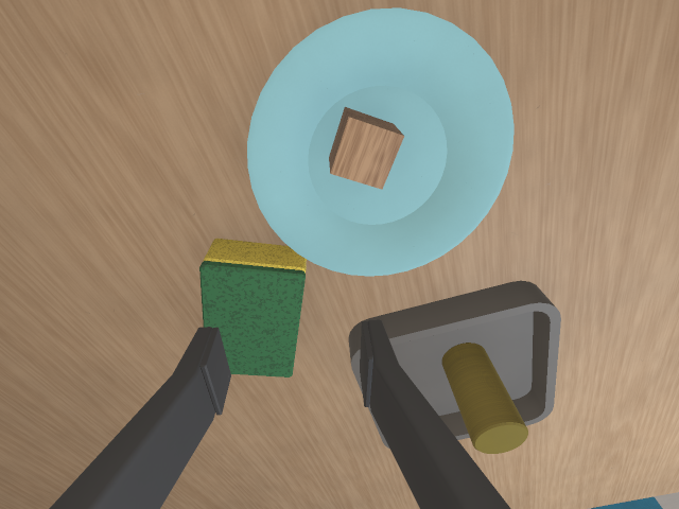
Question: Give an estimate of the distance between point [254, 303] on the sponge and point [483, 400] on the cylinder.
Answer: 17.4 cm

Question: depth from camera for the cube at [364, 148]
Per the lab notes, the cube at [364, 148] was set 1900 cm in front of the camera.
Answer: It looks closer to 16.6 cm, so I'd double-check that 1900 cm.

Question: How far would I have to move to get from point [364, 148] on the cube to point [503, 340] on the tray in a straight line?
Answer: 21.6 cm

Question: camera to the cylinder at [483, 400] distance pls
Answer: 24.2 cm

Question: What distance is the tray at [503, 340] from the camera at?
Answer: 28.8 cm

